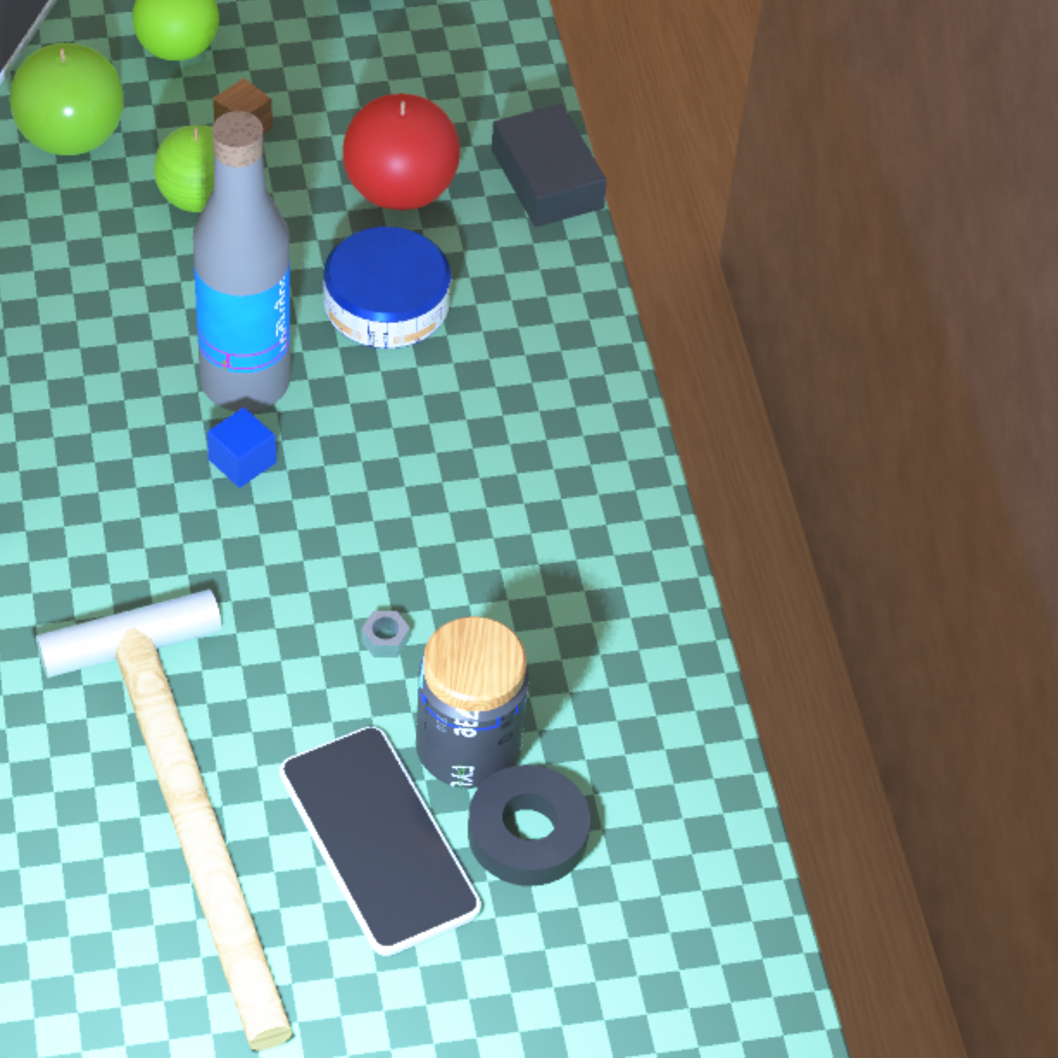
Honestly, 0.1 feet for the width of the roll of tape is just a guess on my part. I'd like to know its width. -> 0.2 feet
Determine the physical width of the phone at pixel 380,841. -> 0.2 feet
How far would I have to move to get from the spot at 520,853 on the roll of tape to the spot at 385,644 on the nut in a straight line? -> 0.6 feet
